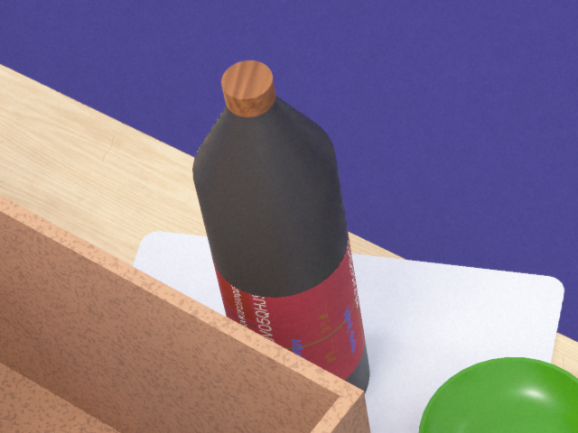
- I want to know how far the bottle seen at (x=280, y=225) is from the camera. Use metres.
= 1.33
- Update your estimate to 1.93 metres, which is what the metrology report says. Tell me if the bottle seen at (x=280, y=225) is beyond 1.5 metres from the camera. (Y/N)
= Y
